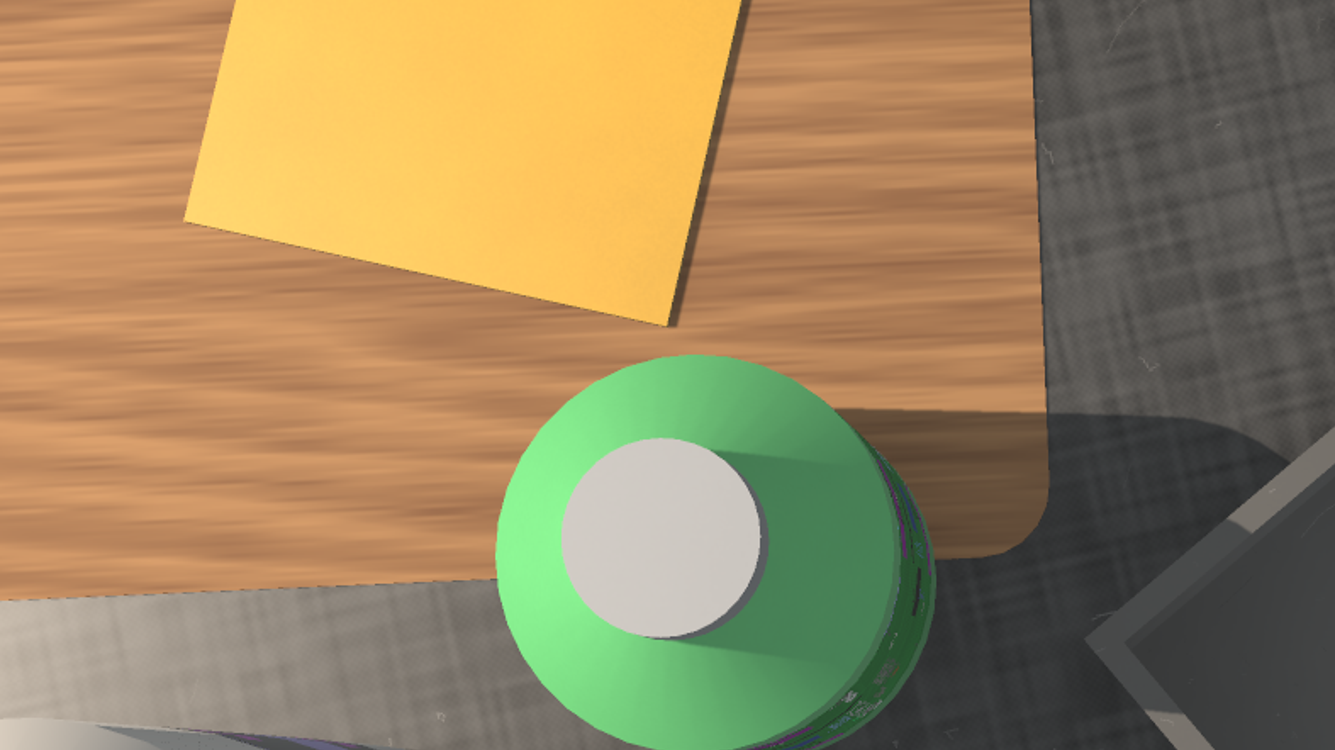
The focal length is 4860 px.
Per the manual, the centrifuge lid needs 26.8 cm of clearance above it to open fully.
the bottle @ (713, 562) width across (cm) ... 6.3
